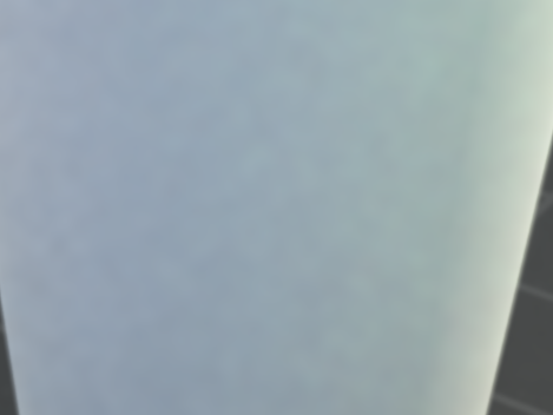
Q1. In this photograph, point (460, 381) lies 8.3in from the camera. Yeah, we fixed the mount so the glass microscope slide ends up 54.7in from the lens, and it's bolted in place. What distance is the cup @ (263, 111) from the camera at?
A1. Roughly 7in.

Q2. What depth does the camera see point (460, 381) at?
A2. 8.3in.

